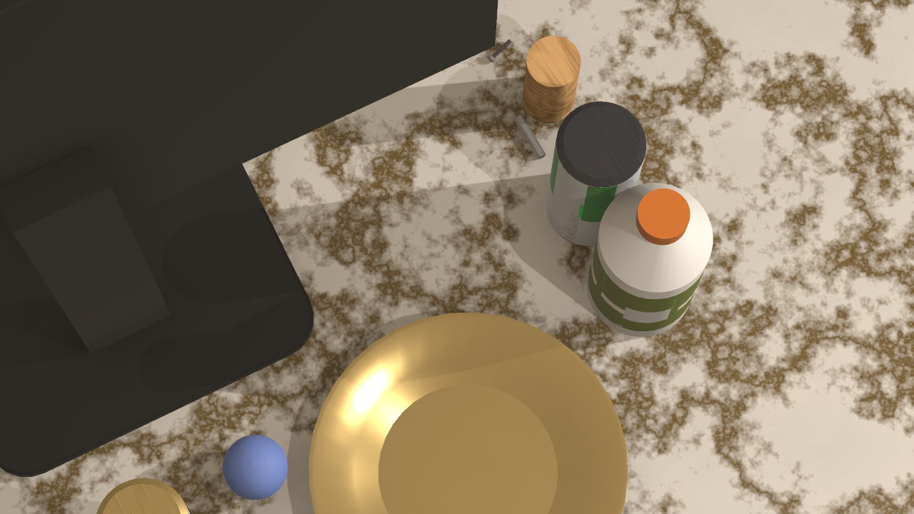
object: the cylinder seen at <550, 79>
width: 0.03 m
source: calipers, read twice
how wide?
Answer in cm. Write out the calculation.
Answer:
True size = 3.0 cm (from the question)
Answer: 3.0 cm
